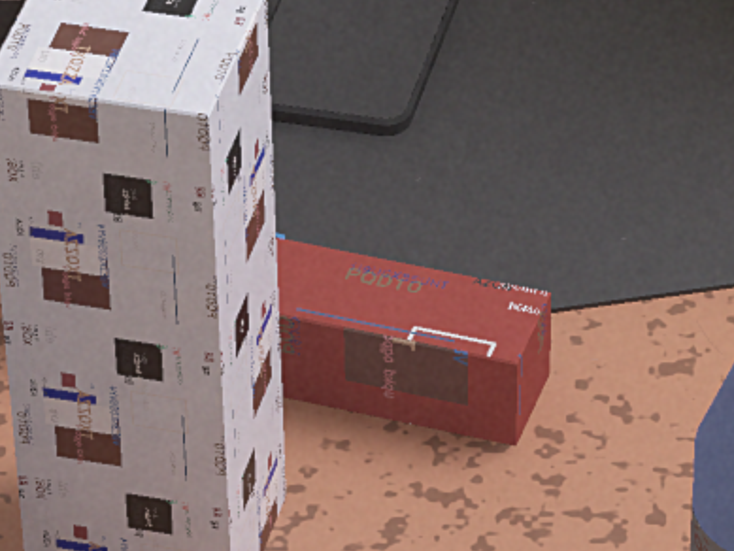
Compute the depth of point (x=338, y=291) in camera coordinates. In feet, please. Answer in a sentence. Relative to the camera, point (x=338, y=291) sits at a depth of 5.3 feet.
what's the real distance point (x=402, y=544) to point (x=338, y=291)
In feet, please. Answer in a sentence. A string stretched from point (x=402, y=544) to point (x=338, y=291) would measure 0.3 feet.
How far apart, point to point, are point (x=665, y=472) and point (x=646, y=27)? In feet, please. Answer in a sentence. A string stretched from point (x=665, y=472) to point (x=646, y=27) would measure 0.9 feet.
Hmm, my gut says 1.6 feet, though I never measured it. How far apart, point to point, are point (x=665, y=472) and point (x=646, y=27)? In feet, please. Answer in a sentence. The direct distance between point (x=665, y=472) and point (x=646, y=27) works out to 0.9 feet.
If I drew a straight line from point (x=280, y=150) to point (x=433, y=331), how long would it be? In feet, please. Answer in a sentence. As the crow flies, point (x=280, y=150) to point (x=433, y=331) is 0.6 feet.
